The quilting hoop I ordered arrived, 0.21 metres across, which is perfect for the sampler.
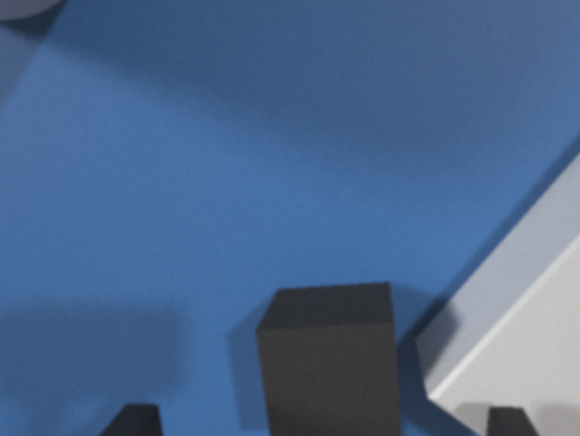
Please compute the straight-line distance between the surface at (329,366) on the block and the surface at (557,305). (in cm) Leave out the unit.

5.8

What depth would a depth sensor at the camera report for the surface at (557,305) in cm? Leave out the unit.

11.5

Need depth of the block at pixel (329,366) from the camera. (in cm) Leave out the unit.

13.1

